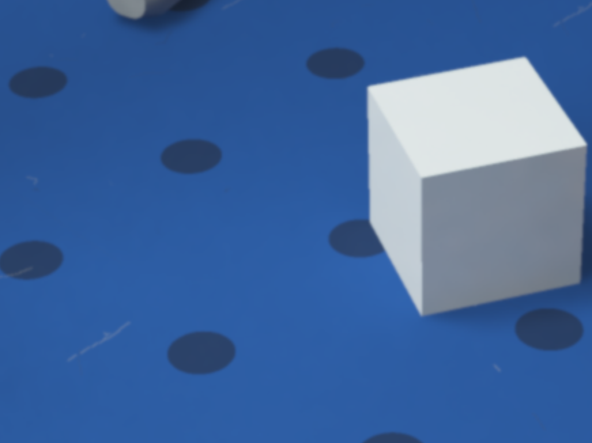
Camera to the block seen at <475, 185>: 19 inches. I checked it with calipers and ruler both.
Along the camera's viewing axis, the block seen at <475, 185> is 19 inches out.
